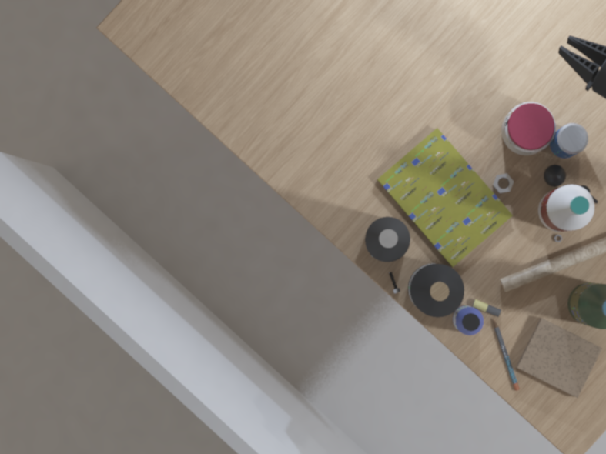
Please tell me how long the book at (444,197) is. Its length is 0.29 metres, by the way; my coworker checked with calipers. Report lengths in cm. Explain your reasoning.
True span ≈ 29.0 cm (from the question)
There's nothing to calculate: the length is 29.0 cm.
